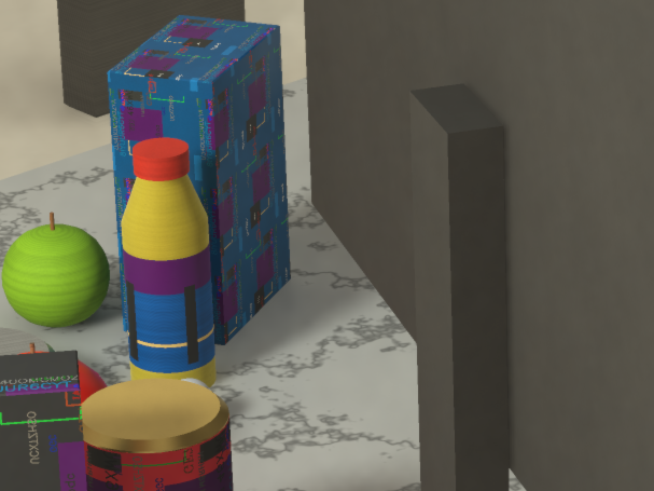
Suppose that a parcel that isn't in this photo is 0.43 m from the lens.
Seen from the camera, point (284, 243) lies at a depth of 2.08 m.
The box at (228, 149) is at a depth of 1.98 m.
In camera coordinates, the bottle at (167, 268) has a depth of 1.92 m.
